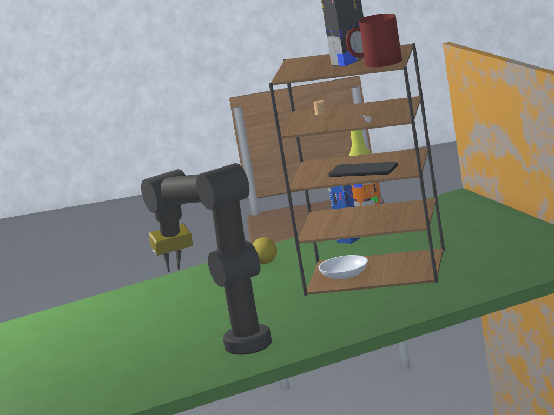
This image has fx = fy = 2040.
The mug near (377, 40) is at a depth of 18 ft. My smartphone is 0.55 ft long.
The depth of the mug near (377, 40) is 18 ft.
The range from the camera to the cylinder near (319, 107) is 19 ft.
